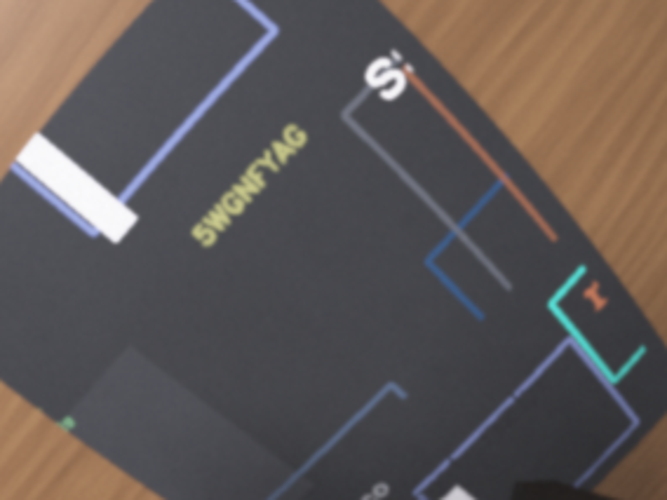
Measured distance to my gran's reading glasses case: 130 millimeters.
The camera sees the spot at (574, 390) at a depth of 197 millimeters.
